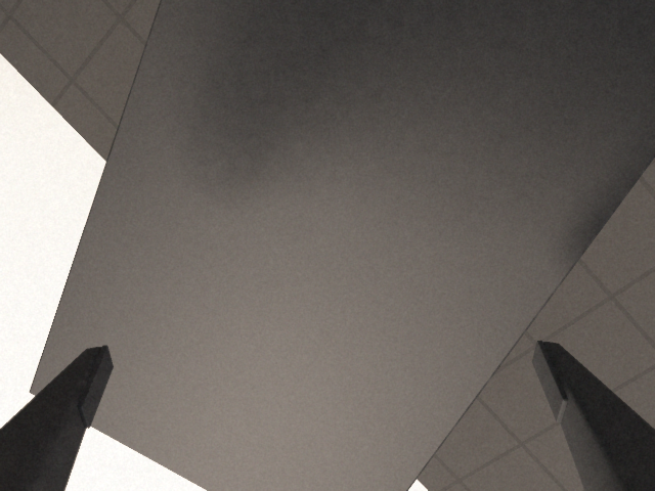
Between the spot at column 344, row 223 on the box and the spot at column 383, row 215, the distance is 0.4 inches.
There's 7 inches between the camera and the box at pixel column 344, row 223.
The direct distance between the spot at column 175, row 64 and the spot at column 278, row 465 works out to 5.4 inches.
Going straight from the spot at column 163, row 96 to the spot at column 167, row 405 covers 4.2 inches.
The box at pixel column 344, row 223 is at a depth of 7 inches.
